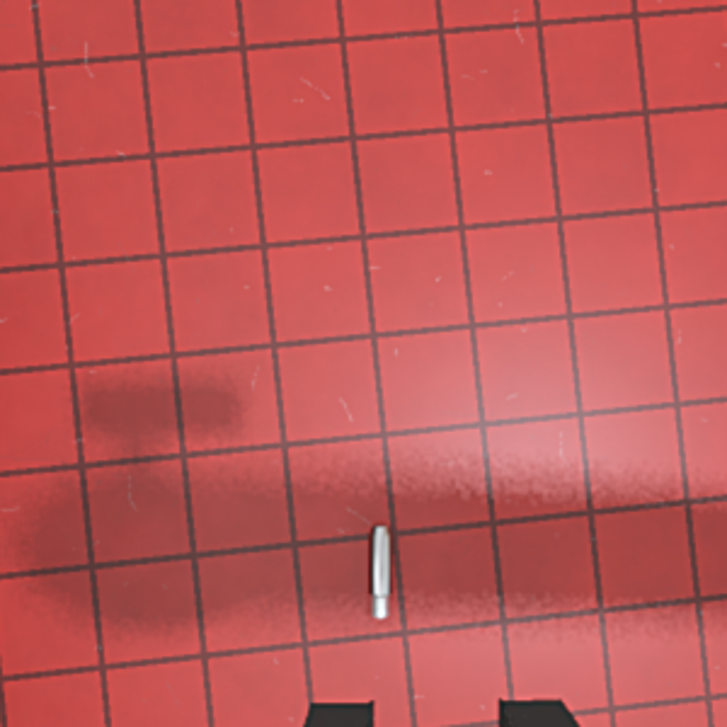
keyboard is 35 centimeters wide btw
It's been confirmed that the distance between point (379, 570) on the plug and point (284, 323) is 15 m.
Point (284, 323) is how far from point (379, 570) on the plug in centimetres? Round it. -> I think there's been a mix-up: it looks like 15 centimeters, not 15 m.
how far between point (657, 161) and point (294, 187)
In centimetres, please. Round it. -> 21 centimeters
